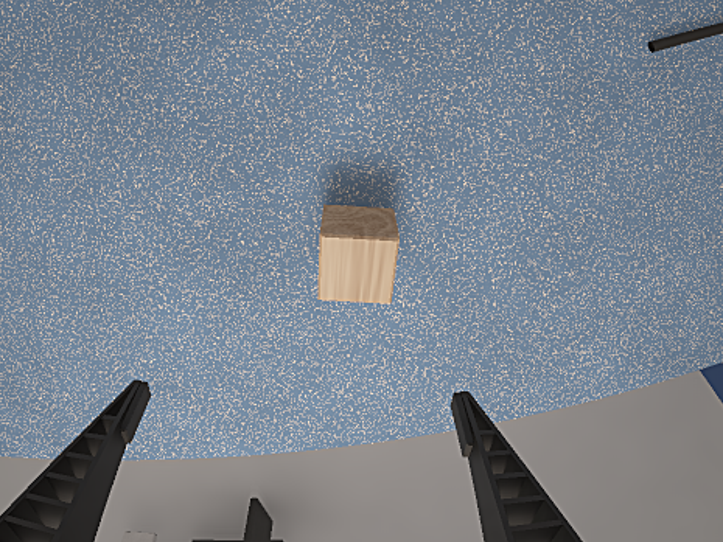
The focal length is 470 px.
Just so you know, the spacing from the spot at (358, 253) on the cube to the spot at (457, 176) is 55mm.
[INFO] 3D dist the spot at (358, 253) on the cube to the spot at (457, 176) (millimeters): 55
